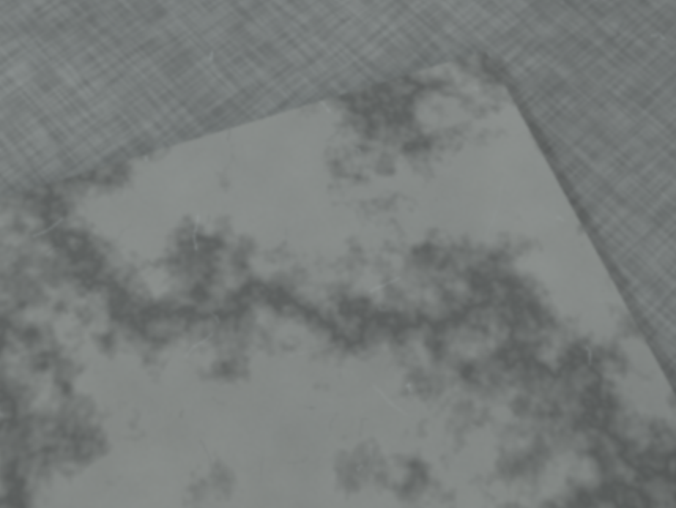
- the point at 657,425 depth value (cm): 22.9
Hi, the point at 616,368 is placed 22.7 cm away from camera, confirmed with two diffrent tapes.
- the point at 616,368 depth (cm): 22.7
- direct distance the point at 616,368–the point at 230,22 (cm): 14.1
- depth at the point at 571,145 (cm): 25.6
